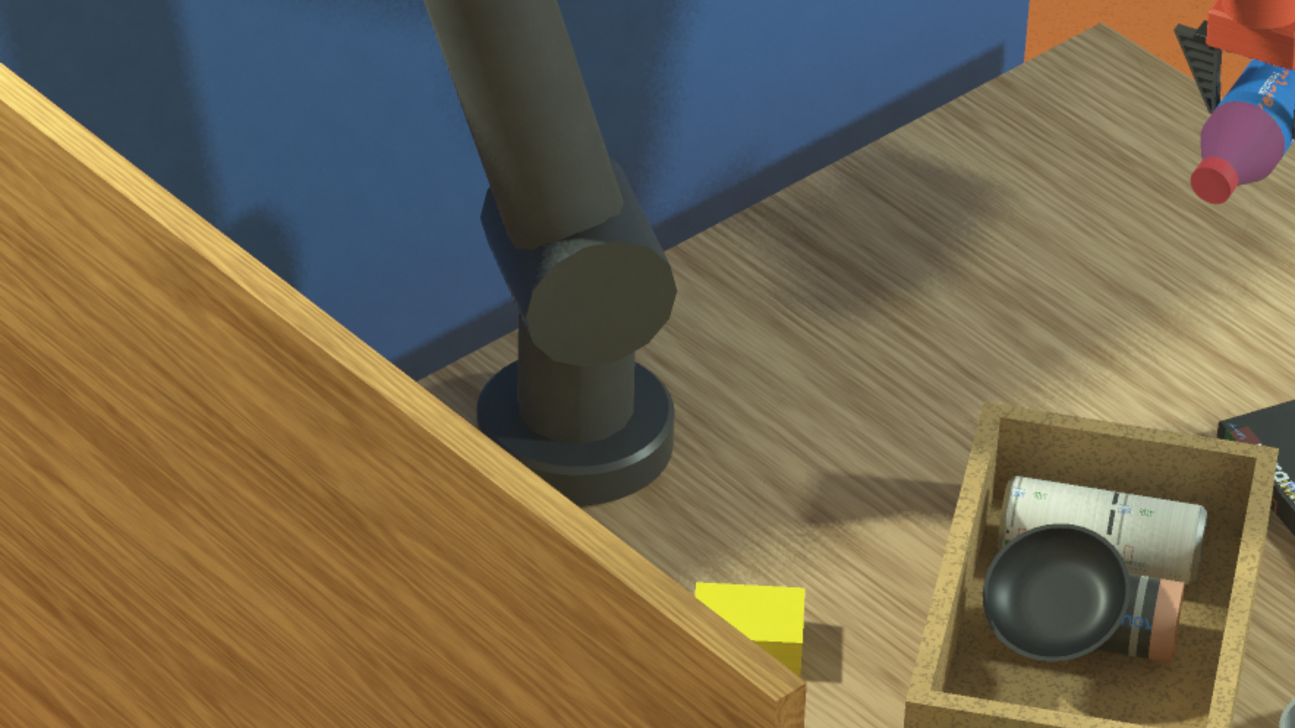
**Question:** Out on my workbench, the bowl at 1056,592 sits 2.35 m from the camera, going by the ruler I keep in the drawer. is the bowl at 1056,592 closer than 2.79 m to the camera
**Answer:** Yes.

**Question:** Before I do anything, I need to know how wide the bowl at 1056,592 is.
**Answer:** 0.07 m

